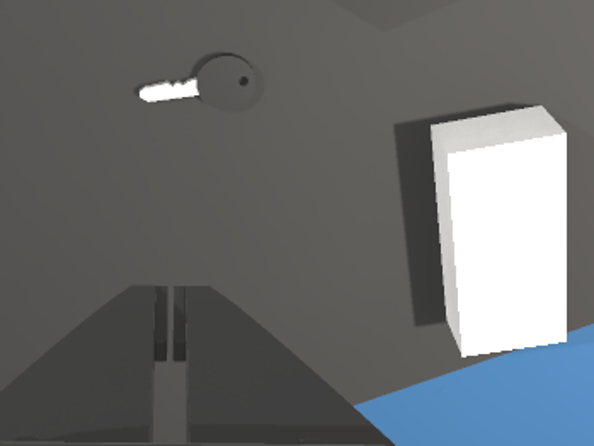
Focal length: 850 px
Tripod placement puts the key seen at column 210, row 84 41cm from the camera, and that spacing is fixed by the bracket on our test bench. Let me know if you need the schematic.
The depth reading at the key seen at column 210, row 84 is 41cm.
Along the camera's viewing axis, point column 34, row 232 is 44.8cm out.
